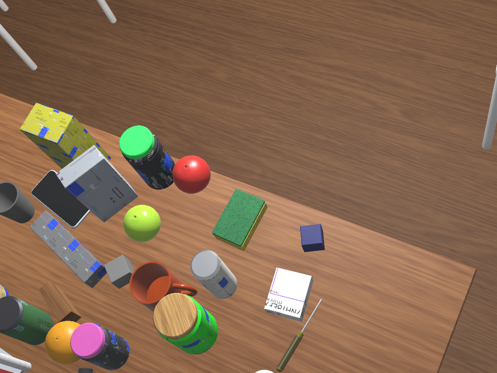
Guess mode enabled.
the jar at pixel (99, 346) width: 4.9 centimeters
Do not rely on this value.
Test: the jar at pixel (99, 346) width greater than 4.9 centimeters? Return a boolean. true
